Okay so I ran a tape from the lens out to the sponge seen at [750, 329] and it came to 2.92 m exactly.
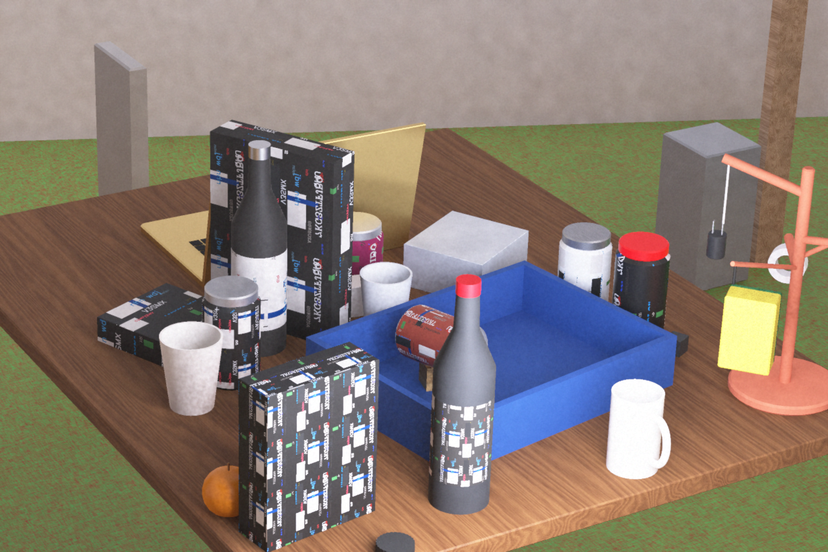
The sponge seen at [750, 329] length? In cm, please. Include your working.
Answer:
Depth = 292.0 cm, as given
Edge pixels: (744, 371), (754, 288)
Apparent span = √((754 − 744)² + (371 − 288)²) = 84 px
Focal length ≈ 2320 px
Physical span = depth × apparent span / focal length = 292.0 × 84 / 2320 = 10.6 cm
